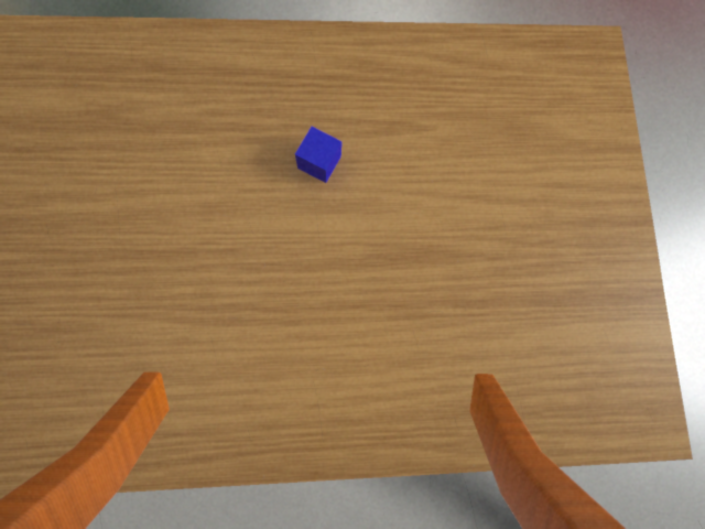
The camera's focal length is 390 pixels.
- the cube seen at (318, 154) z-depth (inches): 12
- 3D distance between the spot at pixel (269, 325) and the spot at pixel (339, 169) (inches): 5.7
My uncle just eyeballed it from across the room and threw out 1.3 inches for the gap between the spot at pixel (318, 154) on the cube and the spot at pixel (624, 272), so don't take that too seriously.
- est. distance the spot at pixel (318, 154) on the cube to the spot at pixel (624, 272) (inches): 11
